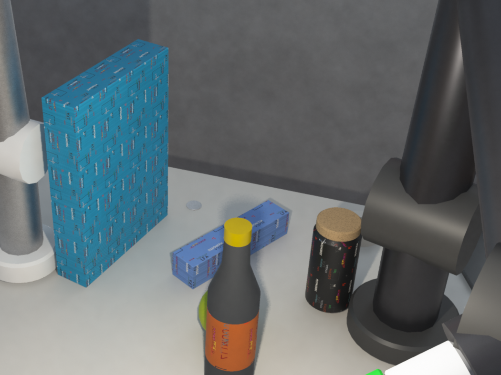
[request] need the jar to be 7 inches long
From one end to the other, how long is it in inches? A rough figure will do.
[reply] About 6 inches.
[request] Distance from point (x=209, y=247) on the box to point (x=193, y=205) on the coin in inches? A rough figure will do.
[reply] About 6 inches.
